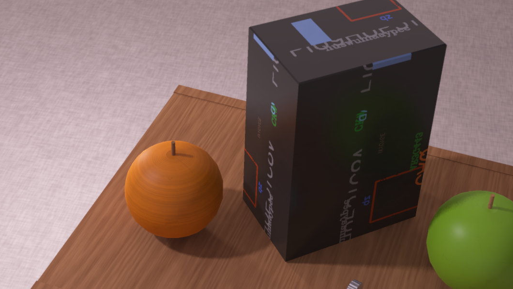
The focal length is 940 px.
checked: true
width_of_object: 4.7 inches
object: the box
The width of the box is 4.7 inches.
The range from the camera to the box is 21.9 inches.
